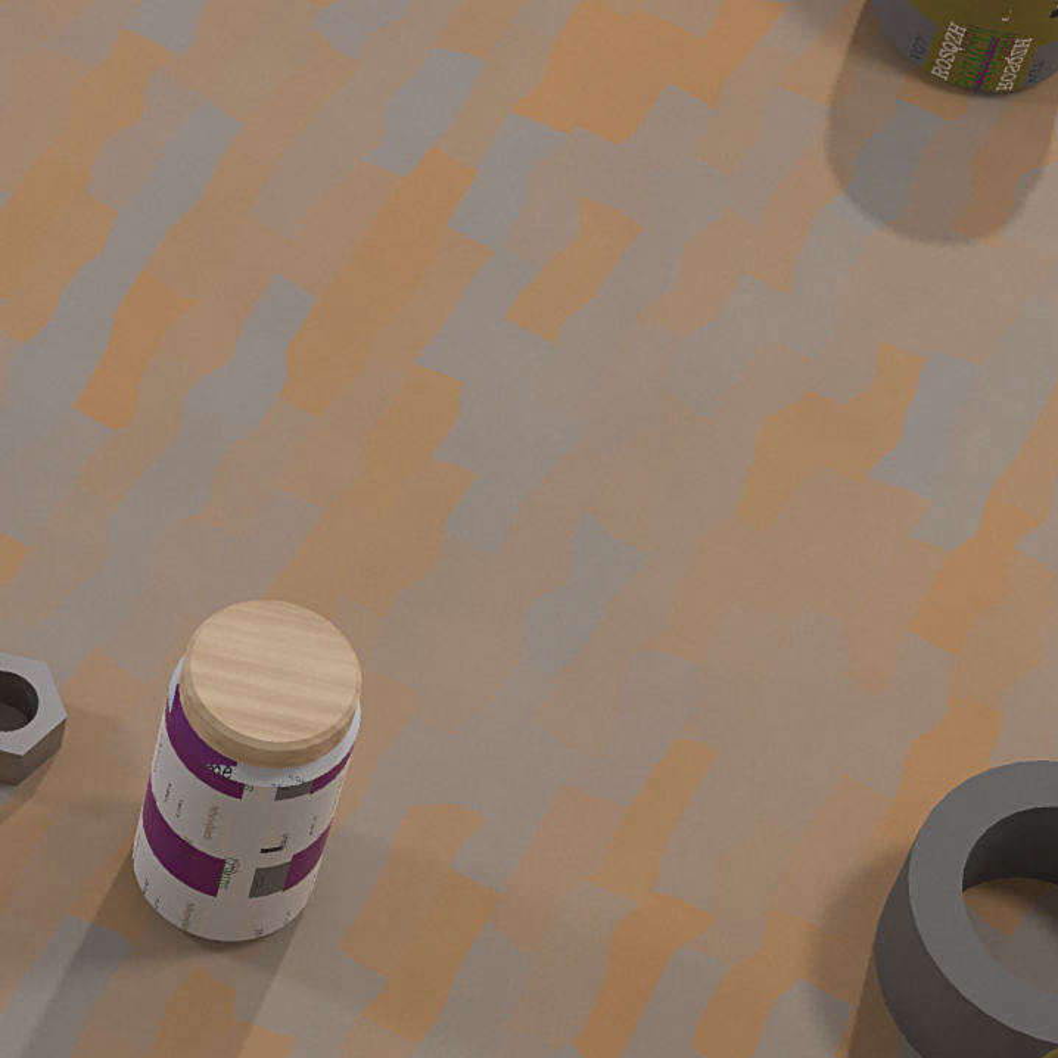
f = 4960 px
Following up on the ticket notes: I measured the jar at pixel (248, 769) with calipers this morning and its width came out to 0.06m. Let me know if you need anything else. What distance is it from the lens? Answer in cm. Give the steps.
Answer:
Real size ≈ 6.0 cm (from the question)
Edge pixels: (157, 744), (338, 796)
Size in pixels = sqrt((338 - 157)^2 + (796 - 744)^2) = 188 px
Depth = focal length * real size / size in pixels = 4960 * 6.0 / 188 = 158.3 cm
